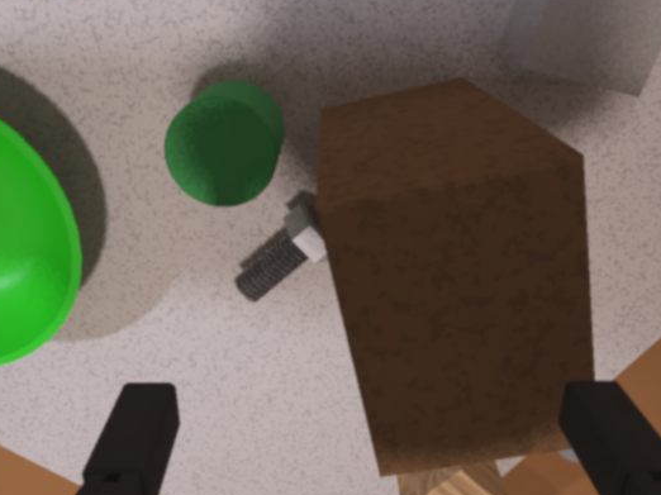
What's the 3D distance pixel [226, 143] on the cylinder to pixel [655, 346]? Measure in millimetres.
About 180 mm, straight-line.
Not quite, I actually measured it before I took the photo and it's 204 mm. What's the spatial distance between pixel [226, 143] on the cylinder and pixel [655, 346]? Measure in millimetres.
204 mm
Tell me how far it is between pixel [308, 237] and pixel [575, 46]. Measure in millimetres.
105 mm
